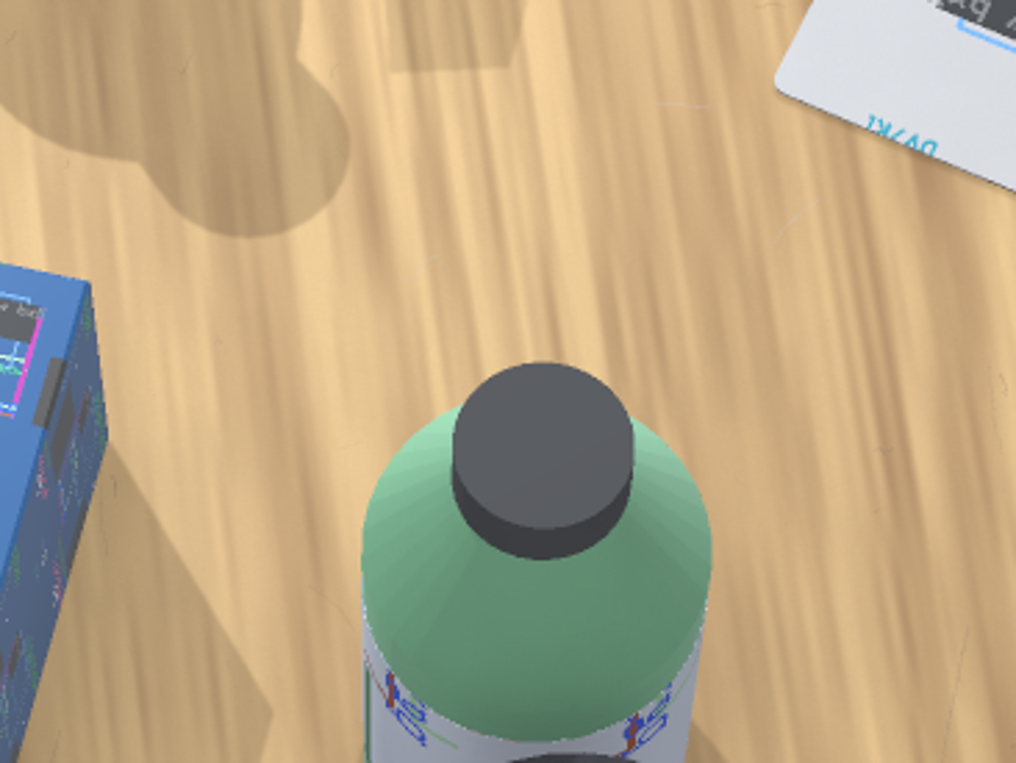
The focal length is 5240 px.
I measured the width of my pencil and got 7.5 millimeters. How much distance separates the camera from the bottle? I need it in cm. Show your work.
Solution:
Physical size ≈ 5.9 cm
Endpoints: (362, 602), (706, 602)
Size in pixels = 706 - 362 = 344 px
Depth = focal length × physical size / size in pixels = 5240 × 5.9 / 344 = 89.9 cm
